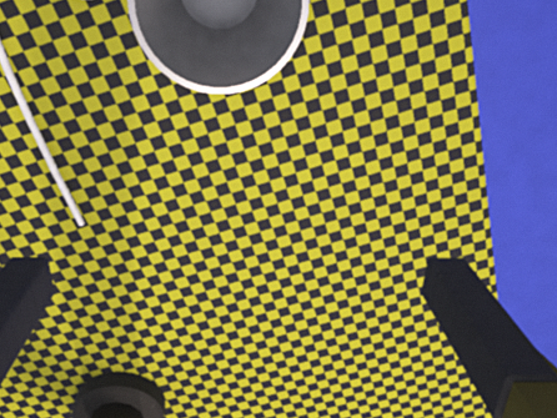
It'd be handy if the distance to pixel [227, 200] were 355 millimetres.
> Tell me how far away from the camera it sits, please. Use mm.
373 millimetres
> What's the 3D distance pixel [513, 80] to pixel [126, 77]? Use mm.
1130 millimetres
